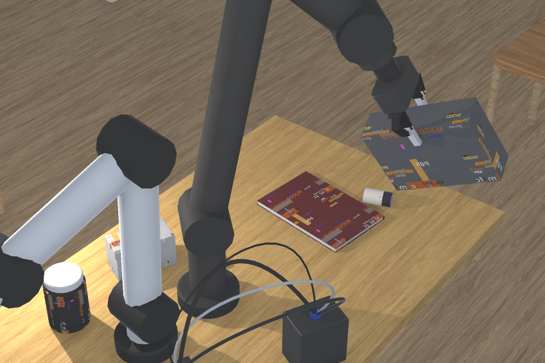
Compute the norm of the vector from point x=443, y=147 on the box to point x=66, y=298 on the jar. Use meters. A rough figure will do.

Approx. 0.7m.

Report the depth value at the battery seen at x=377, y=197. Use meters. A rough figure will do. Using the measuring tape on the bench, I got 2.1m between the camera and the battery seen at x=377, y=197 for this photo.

2.1m.

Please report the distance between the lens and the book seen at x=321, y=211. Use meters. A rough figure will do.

Approx. 2.1m.

